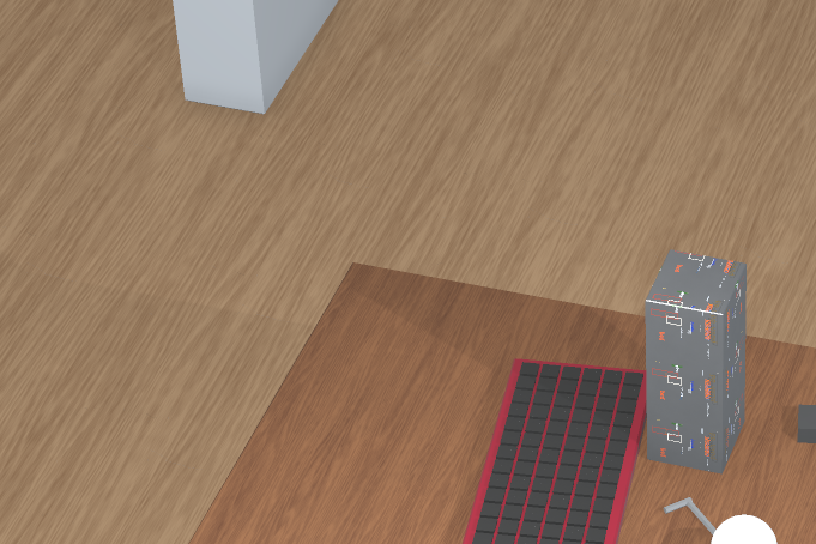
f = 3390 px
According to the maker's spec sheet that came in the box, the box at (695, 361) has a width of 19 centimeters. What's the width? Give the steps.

True span ≈ 19.0 cm, as given
There's nothing to calculate: the width is 19.0 cm.
